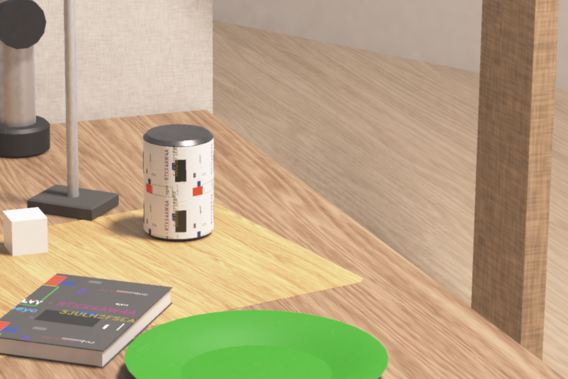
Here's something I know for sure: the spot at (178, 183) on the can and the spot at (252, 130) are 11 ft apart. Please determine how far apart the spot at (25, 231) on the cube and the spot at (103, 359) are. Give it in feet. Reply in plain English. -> Straight-line distance, the spot at (25, 231) on the cube to the spot at (103, 359): 1.1 ft.
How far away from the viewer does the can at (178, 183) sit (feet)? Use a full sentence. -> Seen from the camera, the can at (178, 183) lies at a depth of 7.6 ft.
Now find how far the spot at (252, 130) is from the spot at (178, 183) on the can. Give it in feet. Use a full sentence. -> The straight-line distance between the spot at (178, 183) on the can and the spot at (252, 130) is 11 ft.
